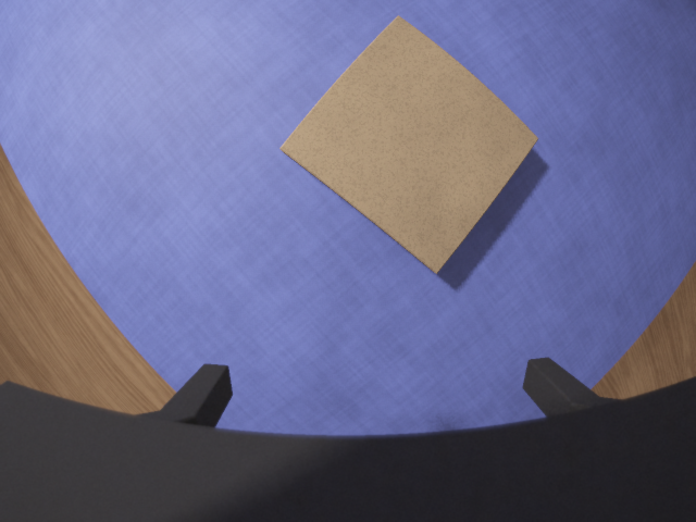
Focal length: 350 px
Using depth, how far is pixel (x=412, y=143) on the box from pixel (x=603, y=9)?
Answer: 0.245 meters
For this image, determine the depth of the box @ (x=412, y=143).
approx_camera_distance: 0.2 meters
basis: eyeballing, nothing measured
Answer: 0.186 meters
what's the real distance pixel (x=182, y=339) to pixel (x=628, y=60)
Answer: 0.434 meters
